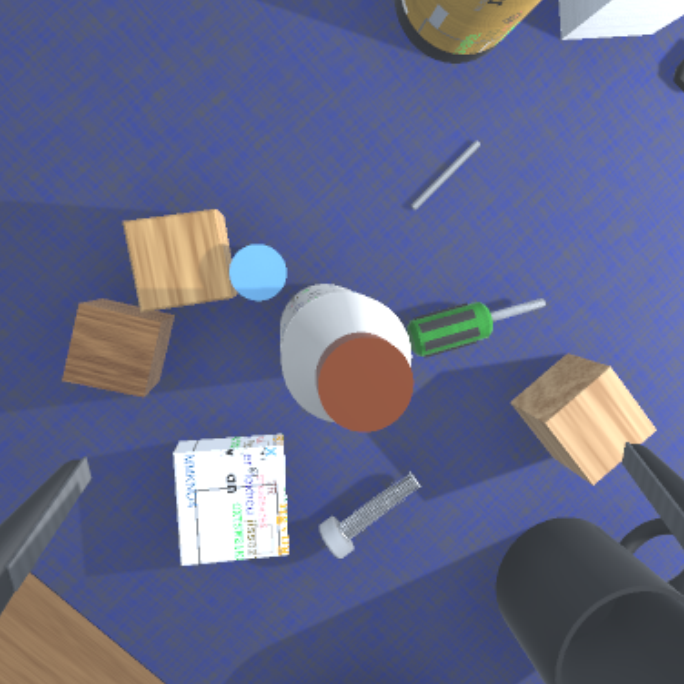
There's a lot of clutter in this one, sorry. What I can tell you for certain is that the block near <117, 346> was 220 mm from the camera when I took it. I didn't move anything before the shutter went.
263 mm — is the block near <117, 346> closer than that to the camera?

Yes.

